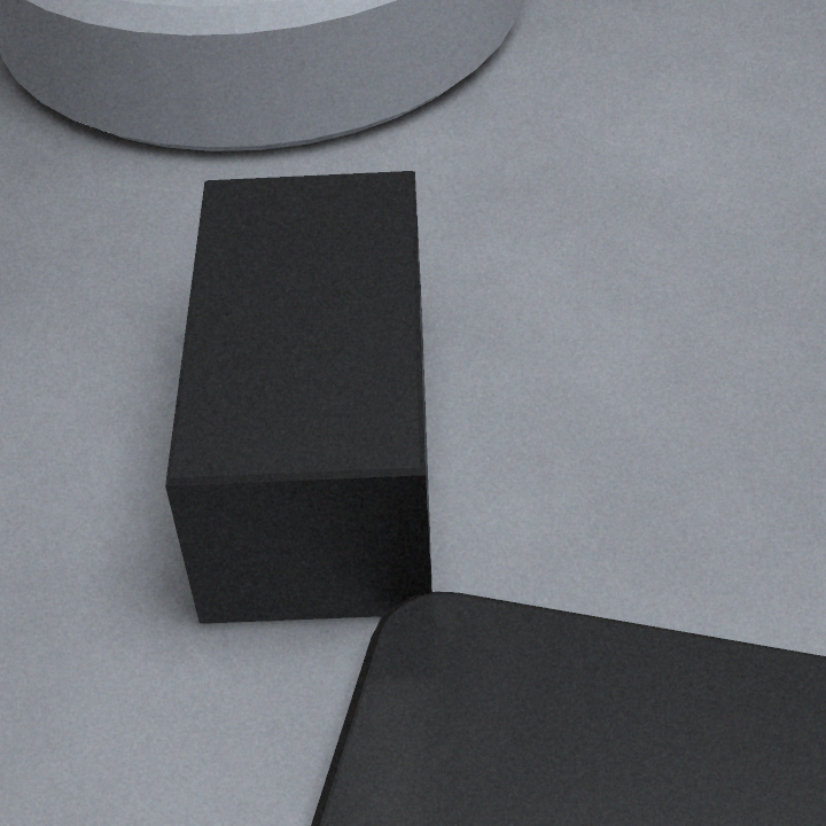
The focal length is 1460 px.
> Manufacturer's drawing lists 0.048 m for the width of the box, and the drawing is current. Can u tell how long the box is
about 0.101 m
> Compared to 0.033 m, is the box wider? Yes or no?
yes
